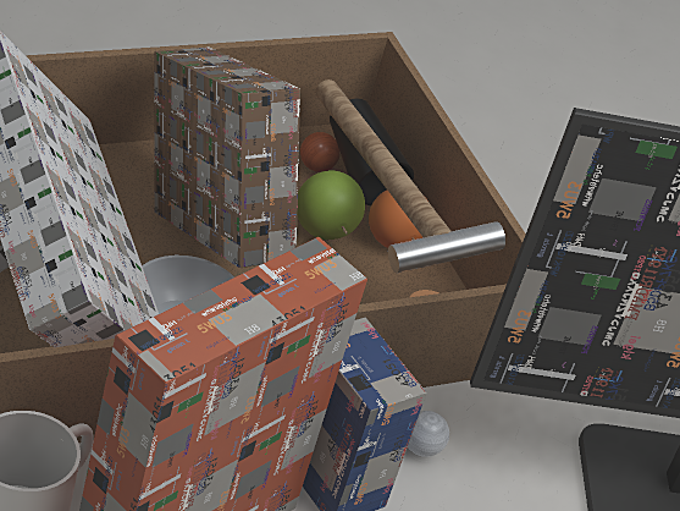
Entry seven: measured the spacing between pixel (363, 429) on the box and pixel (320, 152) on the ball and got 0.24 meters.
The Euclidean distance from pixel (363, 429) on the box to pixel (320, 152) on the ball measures 0.24 meters.
